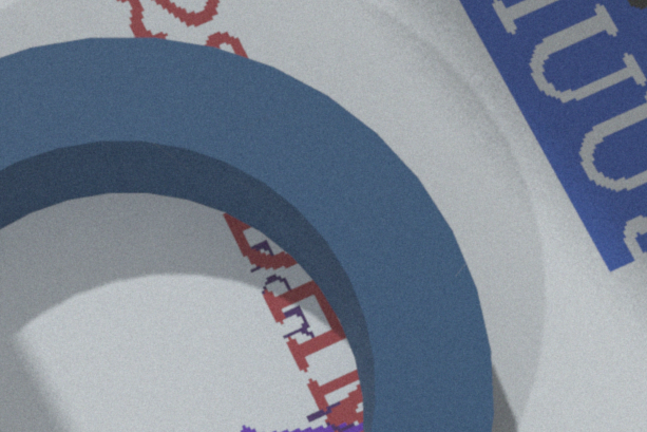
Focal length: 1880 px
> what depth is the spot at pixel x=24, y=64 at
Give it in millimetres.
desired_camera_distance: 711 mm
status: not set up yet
290
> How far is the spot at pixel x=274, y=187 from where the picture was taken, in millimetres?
286
